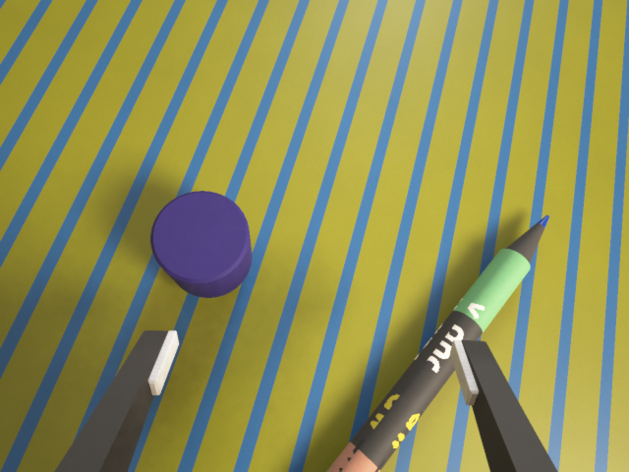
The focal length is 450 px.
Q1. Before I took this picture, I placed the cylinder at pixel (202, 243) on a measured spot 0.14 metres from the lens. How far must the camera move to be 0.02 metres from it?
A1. 0.12 metres.

